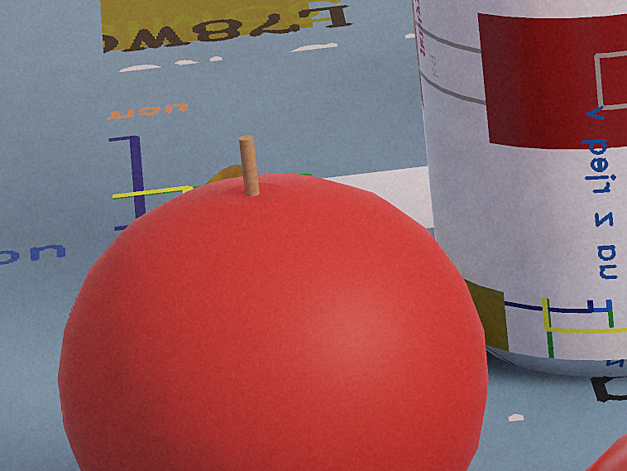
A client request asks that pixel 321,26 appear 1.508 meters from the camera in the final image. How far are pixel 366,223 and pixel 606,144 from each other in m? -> 0.084
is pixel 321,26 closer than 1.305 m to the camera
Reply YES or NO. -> YES
